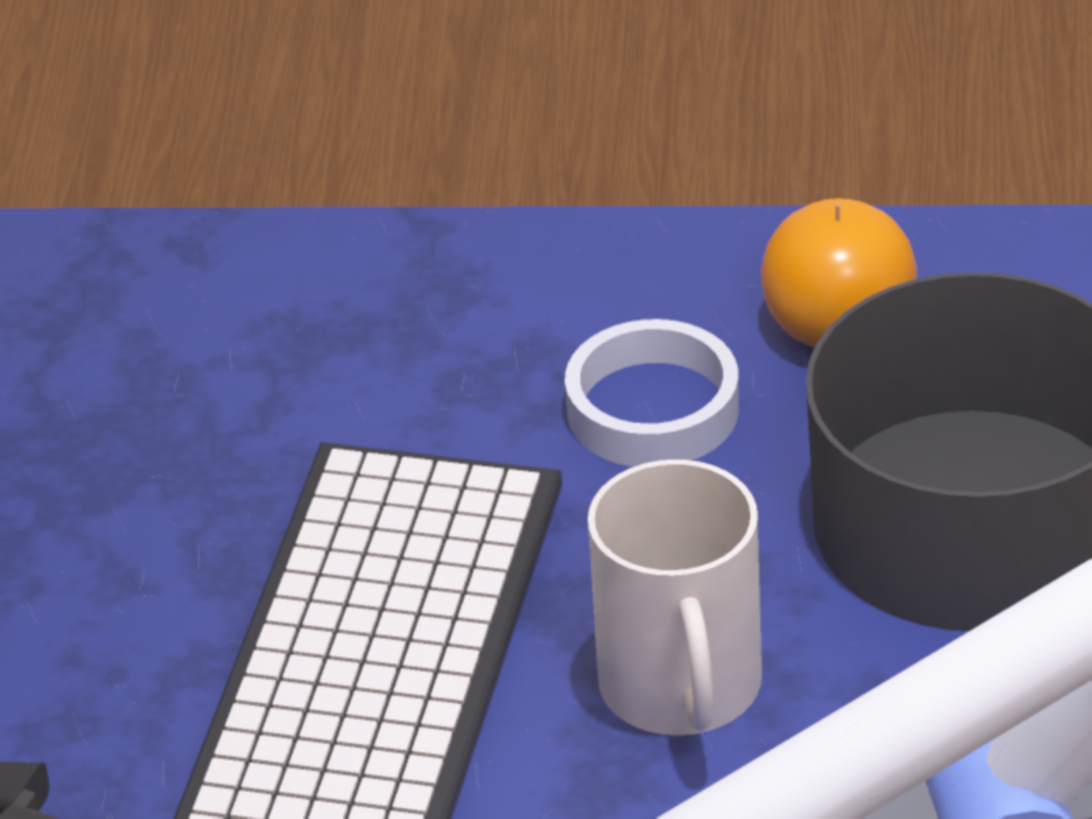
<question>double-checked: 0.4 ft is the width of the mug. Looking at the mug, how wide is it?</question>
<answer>0.4 ft</answer>
